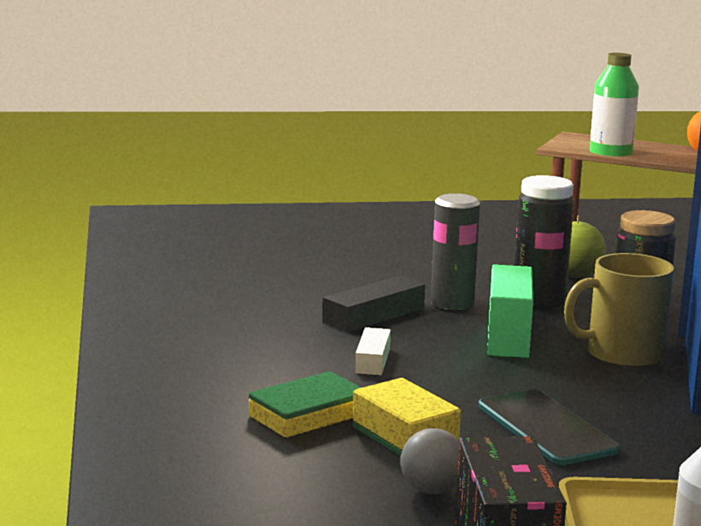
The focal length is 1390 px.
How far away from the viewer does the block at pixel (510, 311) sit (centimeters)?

around 150 centimetres

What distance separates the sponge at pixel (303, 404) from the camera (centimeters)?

around 132 centimetres

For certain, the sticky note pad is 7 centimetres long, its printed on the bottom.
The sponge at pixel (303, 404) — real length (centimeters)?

around 10 centimetres

